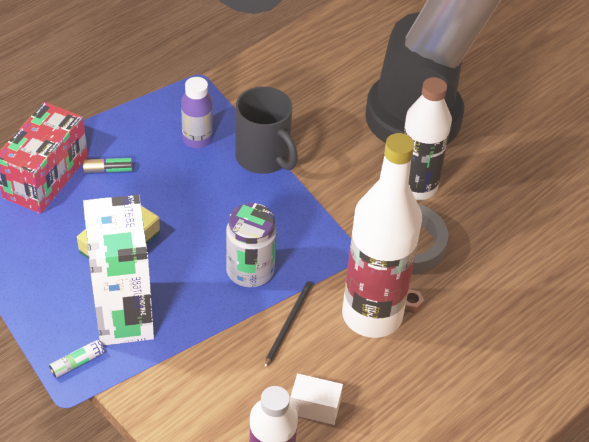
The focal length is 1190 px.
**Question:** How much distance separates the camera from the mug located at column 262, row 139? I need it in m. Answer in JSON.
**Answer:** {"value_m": 1.58}

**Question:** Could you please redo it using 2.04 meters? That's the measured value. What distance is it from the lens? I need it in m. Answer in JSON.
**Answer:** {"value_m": 2.04}

